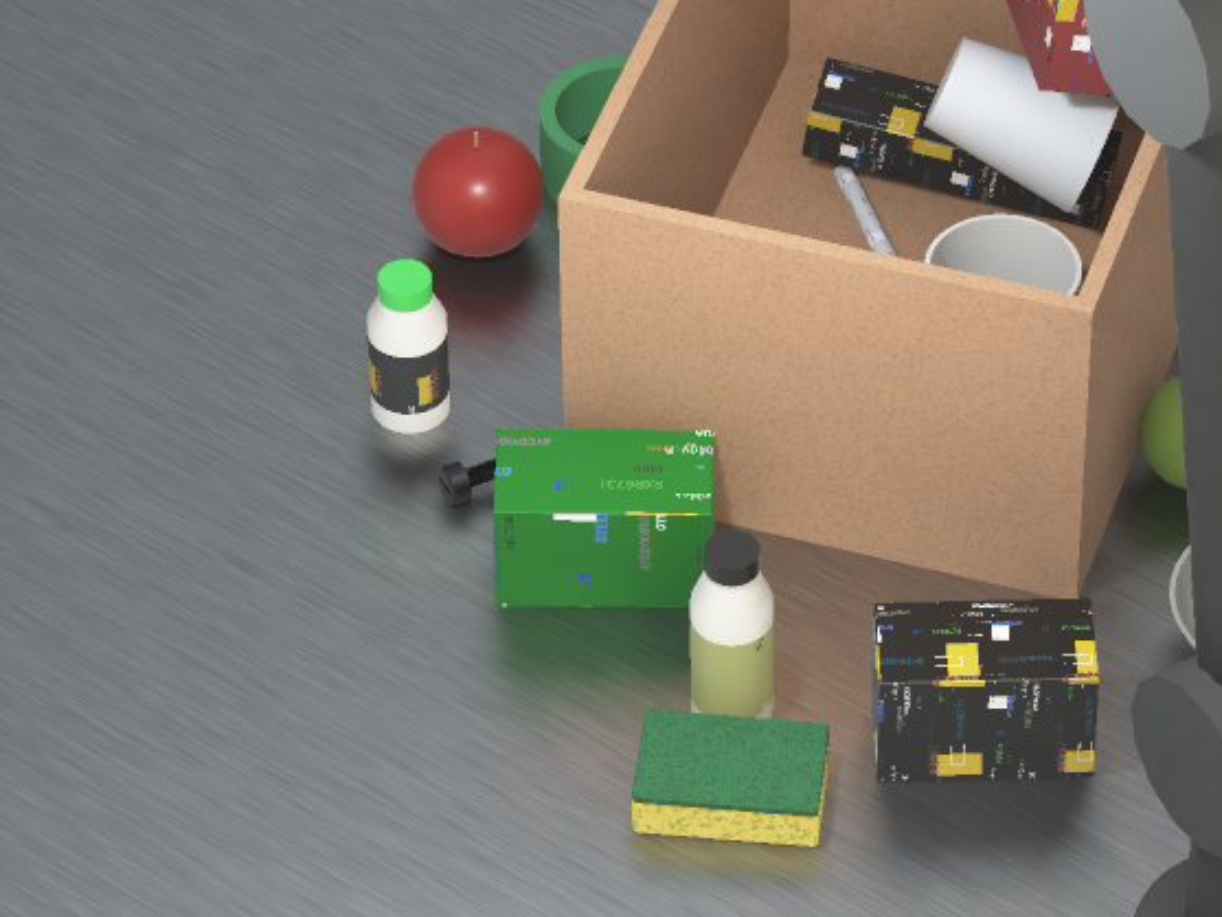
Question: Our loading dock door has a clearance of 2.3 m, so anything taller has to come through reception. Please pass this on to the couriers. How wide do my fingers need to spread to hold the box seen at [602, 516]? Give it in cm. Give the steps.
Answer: Depth: about 346.6 cm
Edges: (494, 518), (714, 518)
Apparent size = 714 - 494 = 220 px
Focal length: about 6340 px
Real size = depth * apparent size / focal length = 346.6 * 220 / 6340 = 12.0 cm
